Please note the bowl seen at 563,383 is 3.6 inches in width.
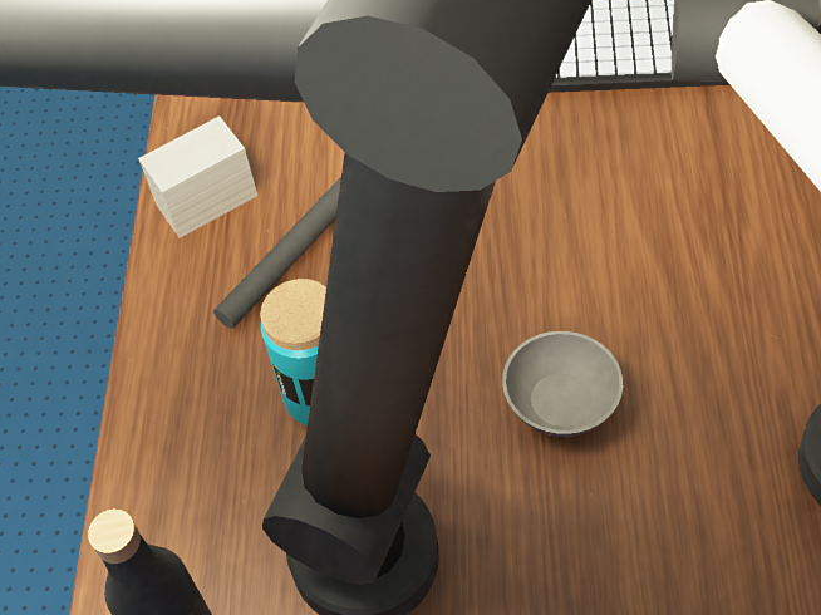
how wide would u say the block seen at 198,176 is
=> 3.6 inches
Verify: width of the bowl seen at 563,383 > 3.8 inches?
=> No.
